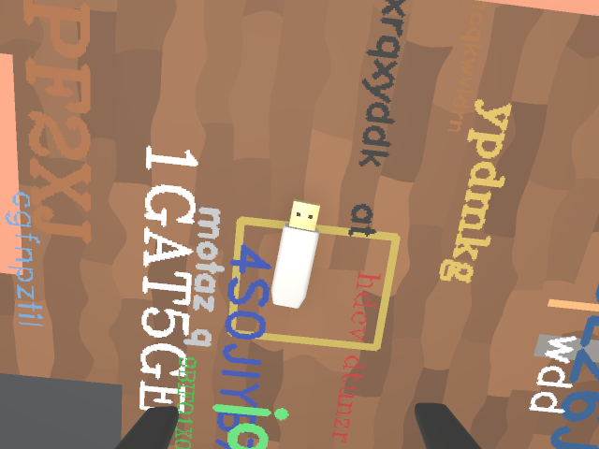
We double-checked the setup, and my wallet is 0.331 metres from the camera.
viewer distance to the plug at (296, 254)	0.21 metres
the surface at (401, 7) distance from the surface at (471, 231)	0.103 metres
